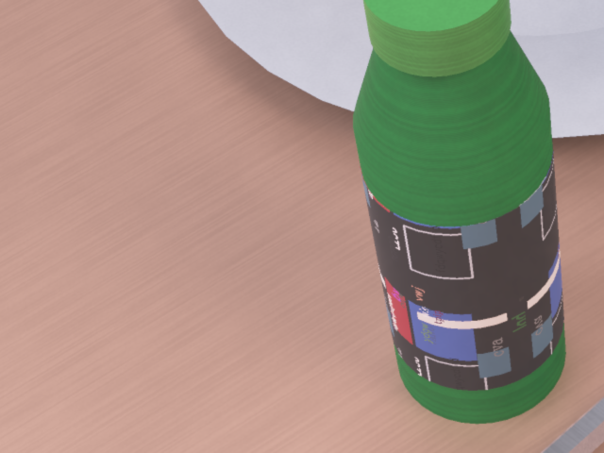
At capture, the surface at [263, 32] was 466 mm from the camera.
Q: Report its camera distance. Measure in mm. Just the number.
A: 466
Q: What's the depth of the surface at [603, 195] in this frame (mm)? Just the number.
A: 431
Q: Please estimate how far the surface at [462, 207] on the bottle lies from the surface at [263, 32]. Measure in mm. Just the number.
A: 140
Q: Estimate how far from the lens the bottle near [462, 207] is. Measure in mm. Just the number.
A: 340
